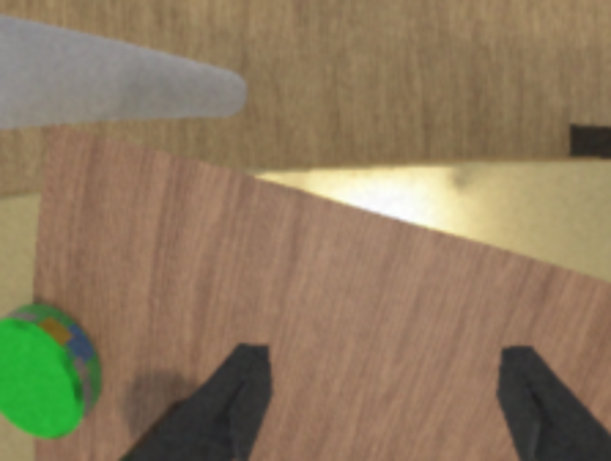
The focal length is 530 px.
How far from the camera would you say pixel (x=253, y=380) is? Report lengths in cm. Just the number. 12.3
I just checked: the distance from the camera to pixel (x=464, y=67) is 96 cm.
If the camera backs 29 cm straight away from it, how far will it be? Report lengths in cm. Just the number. 125
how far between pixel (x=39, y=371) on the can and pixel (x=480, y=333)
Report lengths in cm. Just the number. 26.7
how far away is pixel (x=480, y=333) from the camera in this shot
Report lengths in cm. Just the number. 29
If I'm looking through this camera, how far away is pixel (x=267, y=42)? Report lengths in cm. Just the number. 99.9
